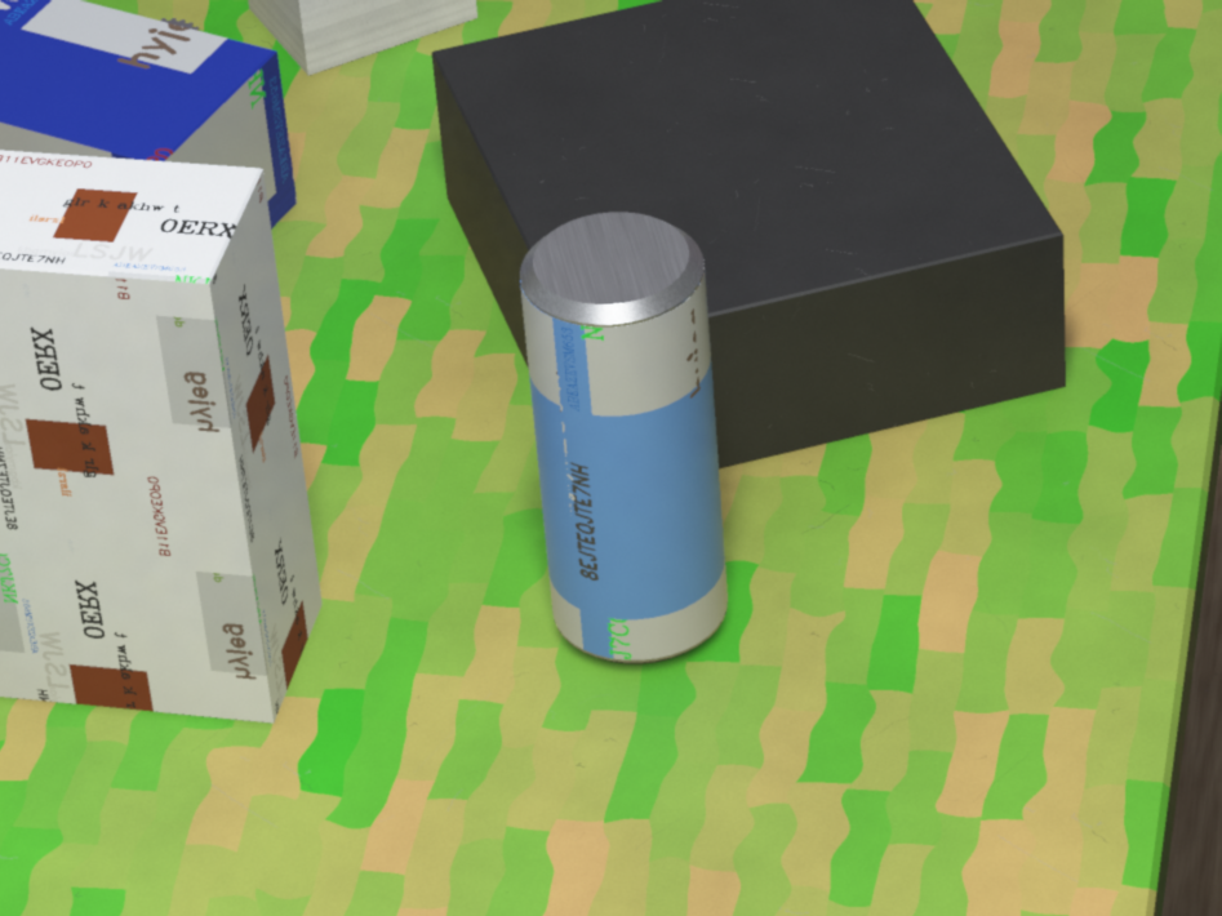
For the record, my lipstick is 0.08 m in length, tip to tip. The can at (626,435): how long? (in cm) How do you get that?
Distance from the camera ≈ 148.2 cm
Opposite edges: (606, 212), (650, 662)
Span in the image = √((650 − 606)² + (662 − 212)²) = 452 px
Focal length ≈ 5050 px
True span = distance from the camera × span in the image ÷ focal length = 148.2 × 452 ÷ 5050 = 13.3 cm
